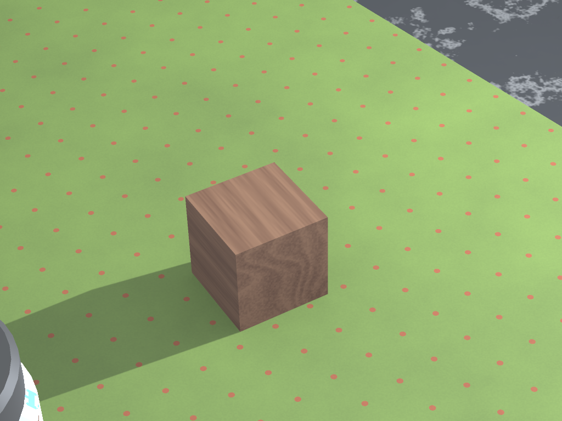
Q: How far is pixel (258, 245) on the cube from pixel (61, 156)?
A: 0.141 metres
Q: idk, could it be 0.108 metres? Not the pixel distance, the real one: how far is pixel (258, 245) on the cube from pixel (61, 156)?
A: 0.141 metres
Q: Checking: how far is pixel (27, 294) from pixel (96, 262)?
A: 0.03 metres
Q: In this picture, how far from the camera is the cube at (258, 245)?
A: 0.499 metres
